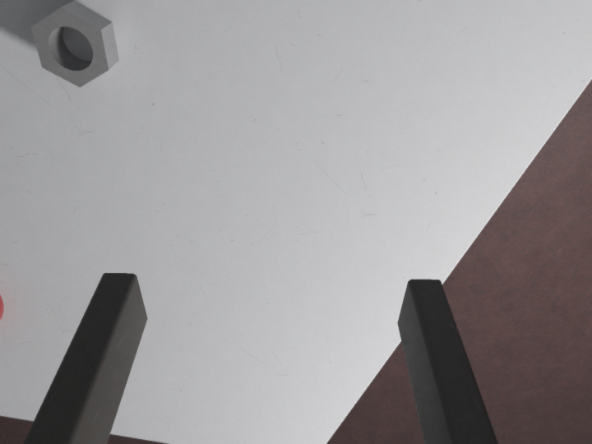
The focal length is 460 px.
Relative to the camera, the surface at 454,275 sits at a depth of 1147 mm.
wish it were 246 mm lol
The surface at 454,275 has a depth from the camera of 1147 mm.
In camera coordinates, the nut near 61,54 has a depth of 227 mm.
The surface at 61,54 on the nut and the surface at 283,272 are 187 mm apart.
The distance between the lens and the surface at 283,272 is 324 mm.
